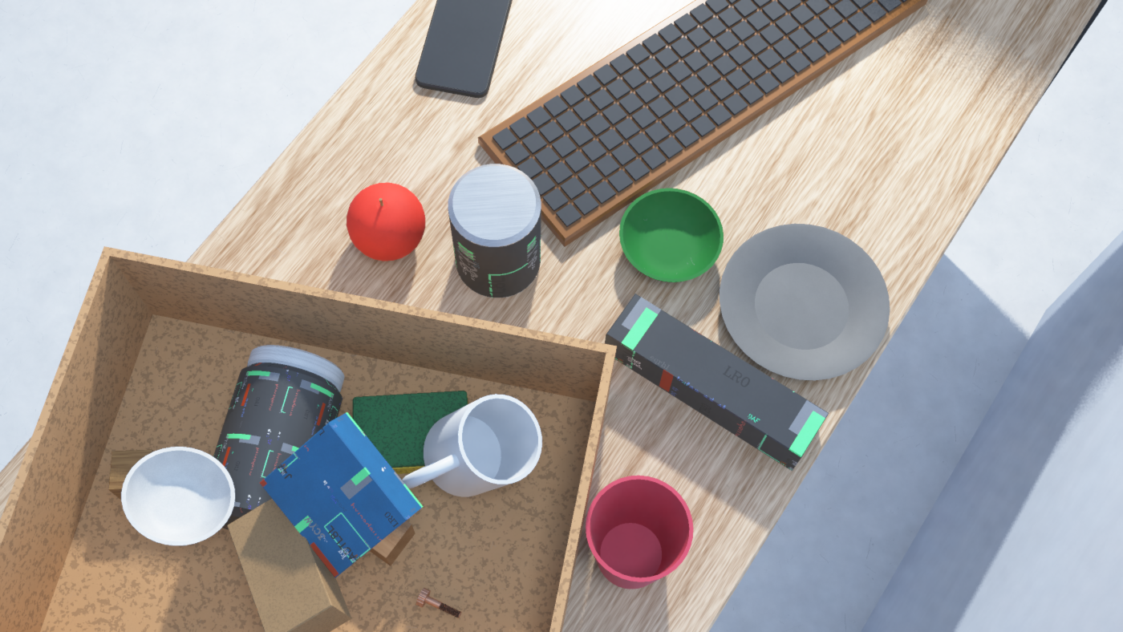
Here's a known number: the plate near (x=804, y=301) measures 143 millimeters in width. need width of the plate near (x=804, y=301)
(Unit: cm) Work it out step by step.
True span = 14.3 cm (as stated)
Answer: 14.3 cm
